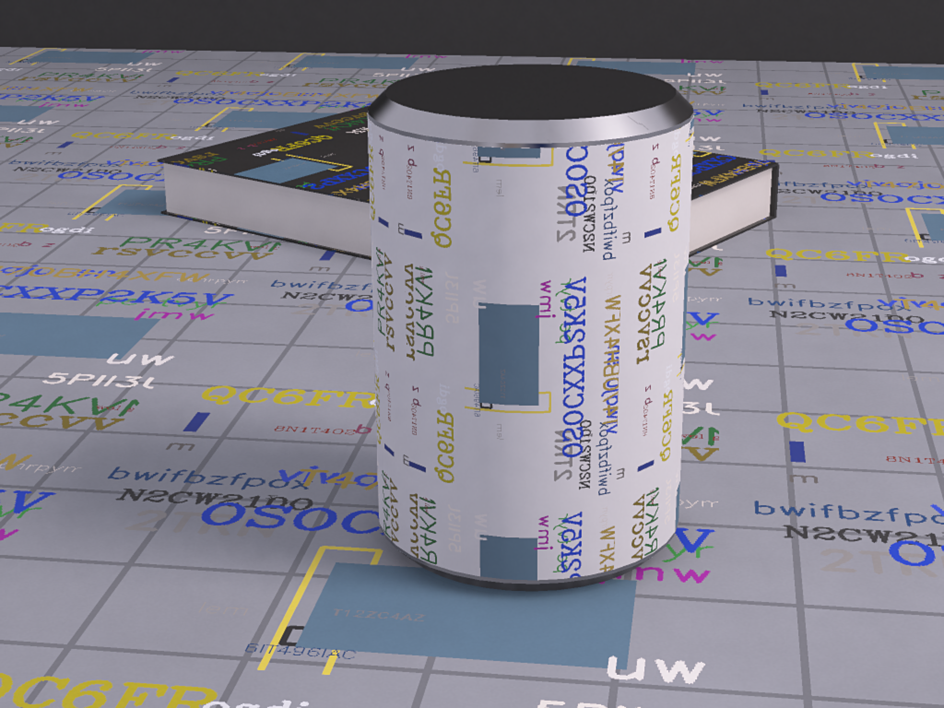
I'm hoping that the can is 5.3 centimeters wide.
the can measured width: 7.2 centimeters
